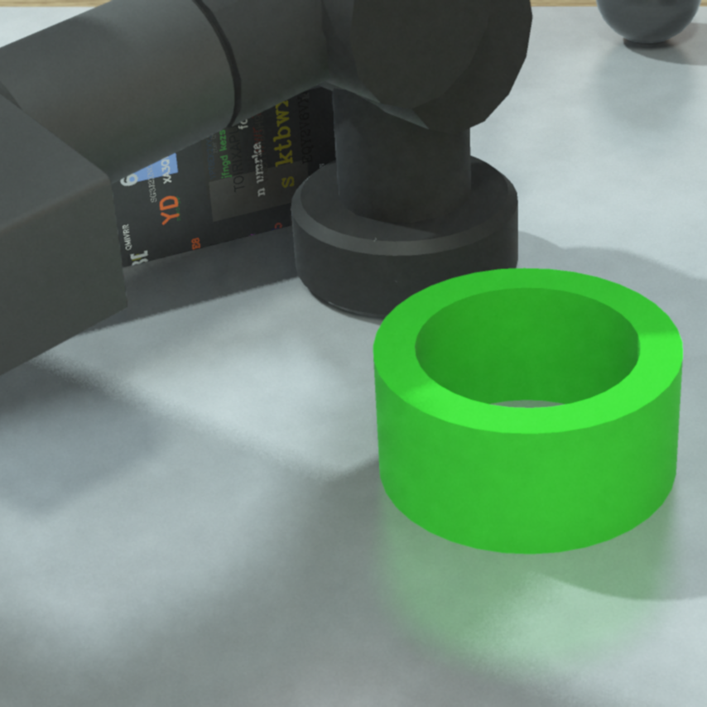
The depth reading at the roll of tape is 0.559 m.
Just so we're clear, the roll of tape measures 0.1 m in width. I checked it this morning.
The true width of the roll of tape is 0.1 m.
